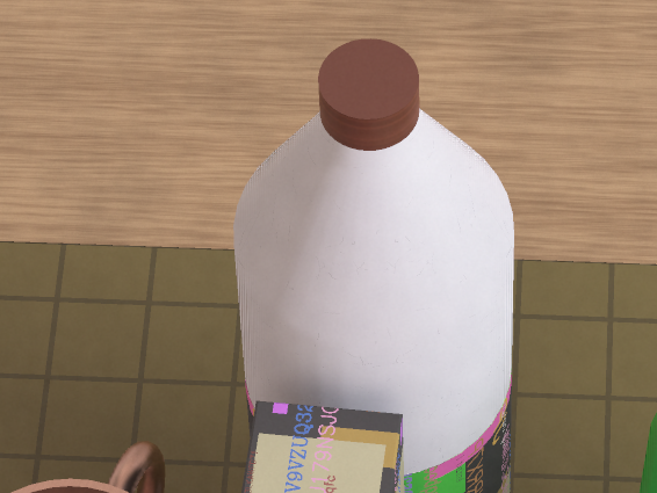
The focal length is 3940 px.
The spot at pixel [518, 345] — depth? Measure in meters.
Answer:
1.48m.
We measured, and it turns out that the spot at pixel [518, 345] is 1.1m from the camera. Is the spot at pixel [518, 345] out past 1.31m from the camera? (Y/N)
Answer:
N.
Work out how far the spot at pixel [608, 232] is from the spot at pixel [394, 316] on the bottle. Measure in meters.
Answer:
0.88m.
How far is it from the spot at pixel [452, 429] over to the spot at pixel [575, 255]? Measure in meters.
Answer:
0.83m.
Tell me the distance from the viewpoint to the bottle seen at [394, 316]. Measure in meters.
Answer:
0.89m.
